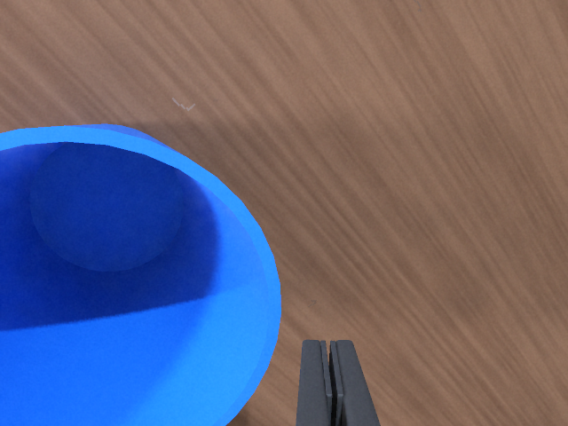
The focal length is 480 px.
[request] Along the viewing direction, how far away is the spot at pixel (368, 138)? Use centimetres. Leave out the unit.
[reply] 21.1
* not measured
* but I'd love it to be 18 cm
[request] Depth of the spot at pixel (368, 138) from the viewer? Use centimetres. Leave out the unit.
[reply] 21.1
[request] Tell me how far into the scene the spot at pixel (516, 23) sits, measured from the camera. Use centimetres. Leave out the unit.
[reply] 21.2
